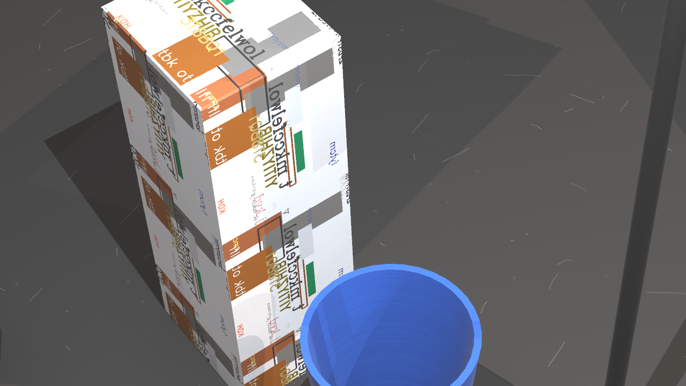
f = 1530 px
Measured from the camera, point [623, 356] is 23.7 in away.
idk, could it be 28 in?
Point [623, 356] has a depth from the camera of 23.7 in.
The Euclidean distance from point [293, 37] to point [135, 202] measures 9.6 in.
